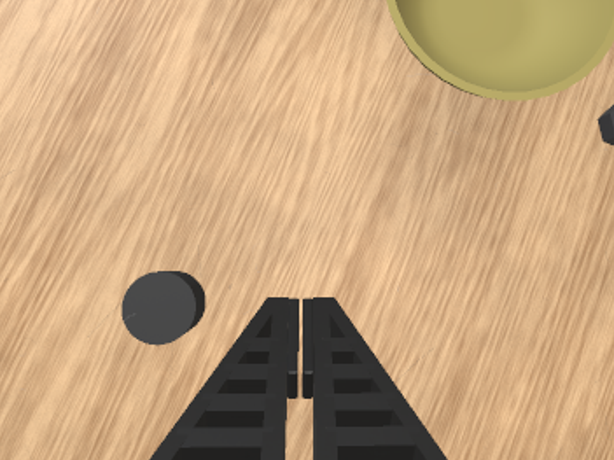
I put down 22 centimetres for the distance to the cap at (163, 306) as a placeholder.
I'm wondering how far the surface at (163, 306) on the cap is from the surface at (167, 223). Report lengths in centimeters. About 3.7 centimetres.
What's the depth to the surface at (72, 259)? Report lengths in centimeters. About 19.1 centimetres.
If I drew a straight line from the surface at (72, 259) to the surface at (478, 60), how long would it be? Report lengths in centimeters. About 16.5 centimetres.
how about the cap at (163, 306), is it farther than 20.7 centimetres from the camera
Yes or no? No.
